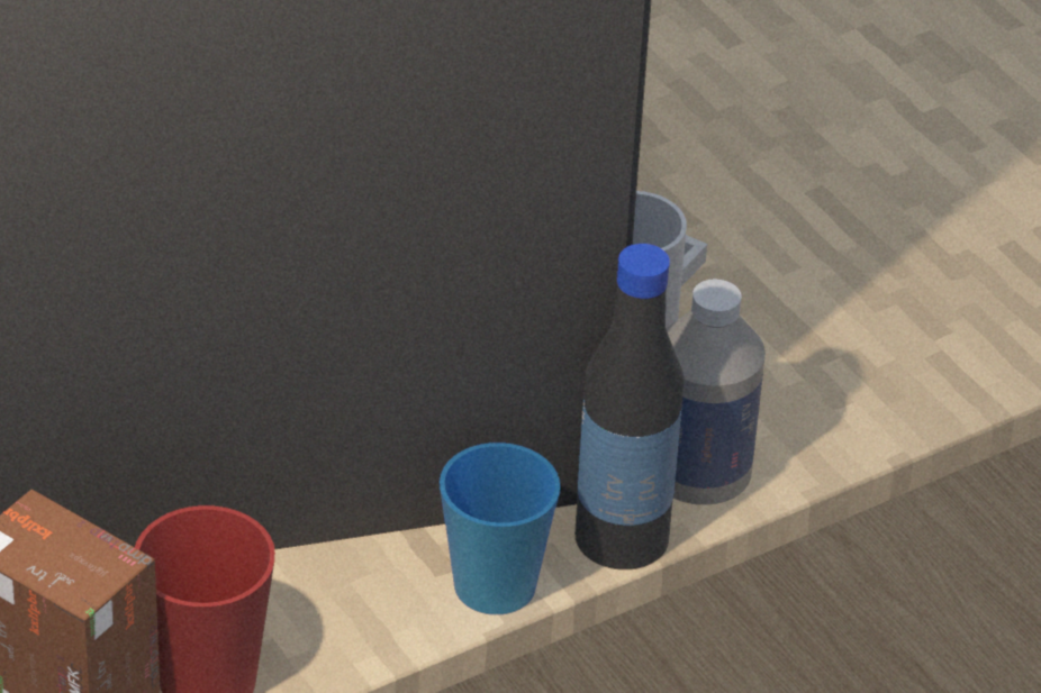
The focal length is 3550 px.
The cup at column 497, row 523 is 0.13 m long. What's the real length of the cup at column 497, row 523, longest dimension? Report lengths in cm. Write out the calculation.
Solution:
True size = 13.0 cm (your figure)
Answer: 13.0 cm
